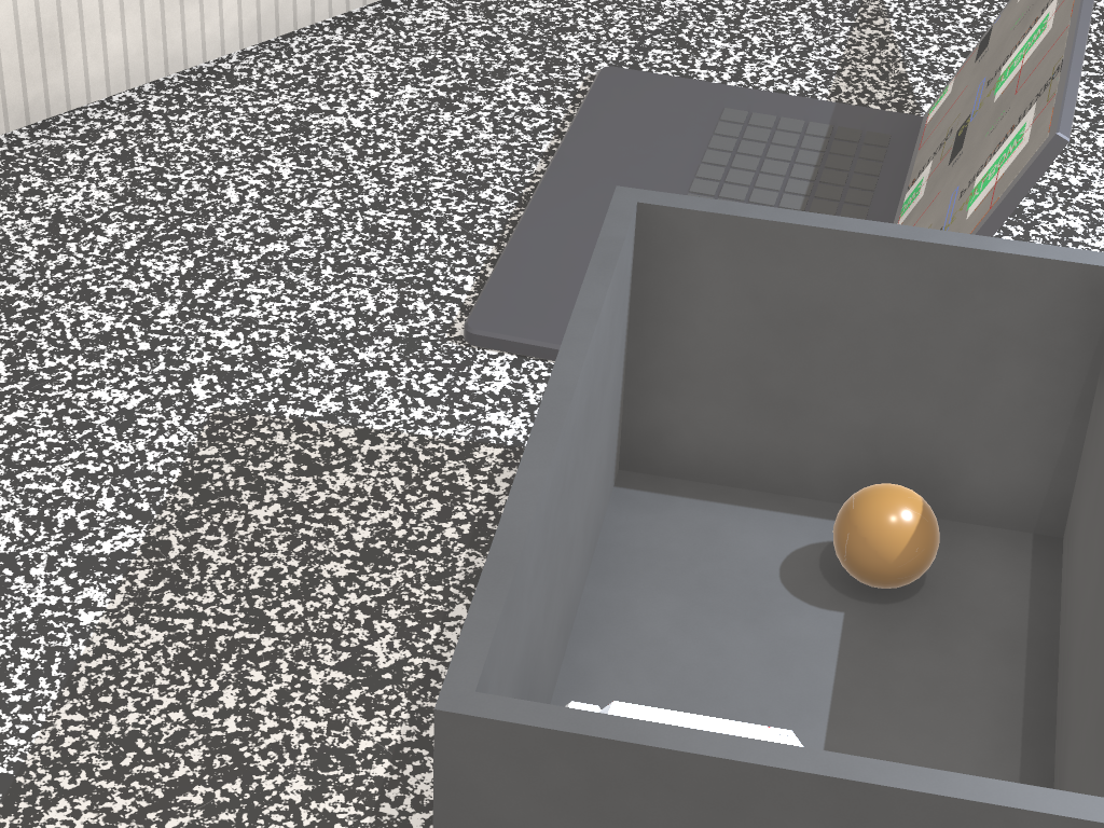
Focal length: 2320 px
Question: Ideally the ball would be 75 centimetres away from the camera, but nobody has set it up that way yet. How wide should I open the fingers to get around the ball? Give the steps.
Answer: Depth ≈ 114.6 cm
Opposite edges: (833, 535), (938, 535)
Apparent size = 938 − 833 = 105 px
Actual size = depth × apparent size ÷ focal length = 114.6 × 105 ÷ 2320 = 5.2 cm
